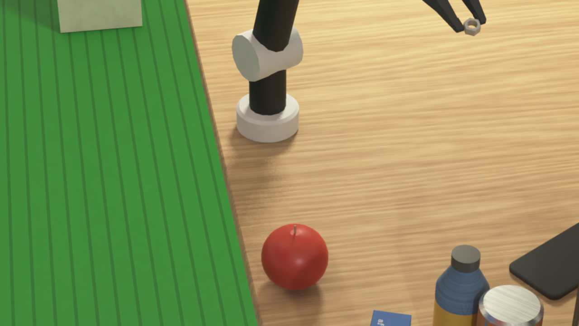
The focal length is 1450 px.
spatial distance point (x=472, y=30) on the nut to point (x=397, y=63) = 57 cm.
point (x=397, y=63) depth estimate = 206 cm.
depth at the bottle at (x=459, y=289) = 150 cm.
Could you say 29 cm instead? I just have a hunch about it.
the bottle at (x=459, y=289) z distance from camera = 150 cm.
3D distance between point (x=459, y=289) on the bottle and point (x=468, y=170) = 39 cm.
